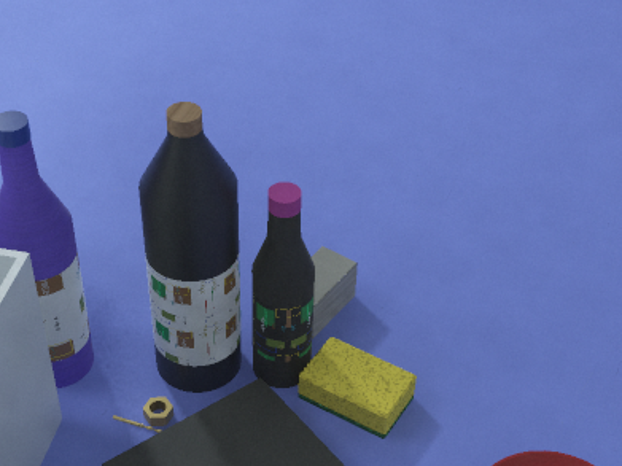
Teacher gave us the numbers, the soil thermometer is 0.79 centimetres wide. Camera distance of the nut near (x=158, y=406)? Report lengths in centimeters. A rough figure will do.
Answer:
107 centimetres
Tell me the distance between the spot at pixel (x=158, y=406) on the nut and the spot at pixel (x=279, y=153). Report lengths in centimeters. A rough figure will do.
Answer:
44 centimetres
